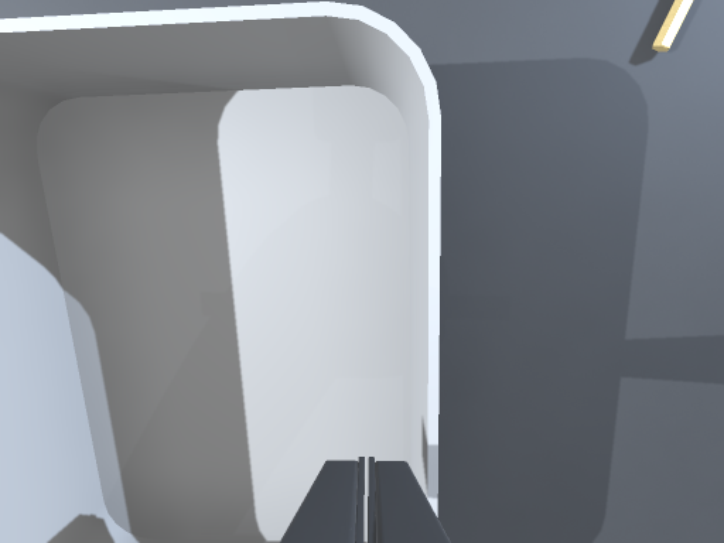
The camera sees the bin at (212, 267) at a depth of 165 mm.
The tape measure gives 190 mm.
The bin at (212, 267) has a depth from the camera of 190 mm.
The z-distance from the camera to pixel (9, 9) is 173 mm.
